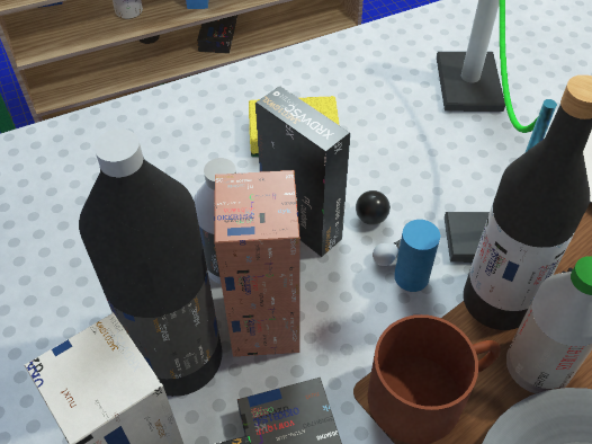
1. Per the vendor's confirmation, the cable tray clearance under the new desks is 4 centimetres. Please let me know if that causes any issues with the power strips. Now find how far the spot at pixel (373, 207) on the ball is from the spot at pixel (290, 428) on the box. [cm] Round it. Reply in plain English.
roughly 27 centimetres
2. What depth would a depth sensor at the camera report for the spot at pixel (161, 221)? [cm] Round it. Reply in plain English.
Depth: 52 centimetres.
